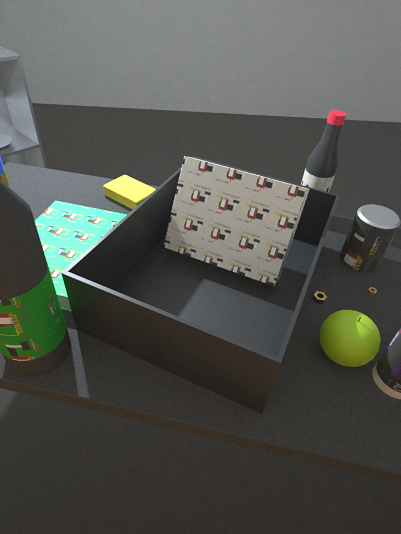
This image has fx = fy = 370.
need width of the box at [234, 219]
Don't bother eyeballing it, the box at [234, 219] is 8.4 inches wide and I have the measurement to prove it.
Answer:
8.4 inches
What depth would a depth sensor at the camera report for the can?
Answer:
roughly 25.3 inches
